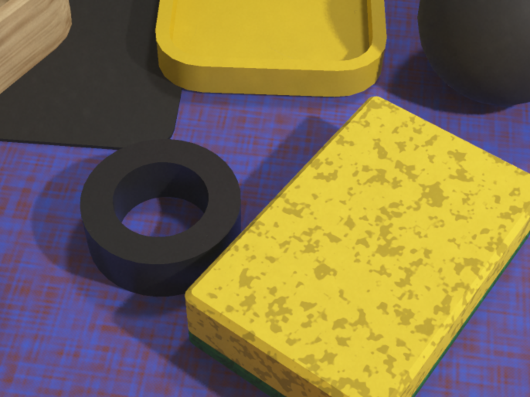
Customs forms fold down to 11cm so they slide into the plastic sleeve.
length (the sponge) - 10.9cm
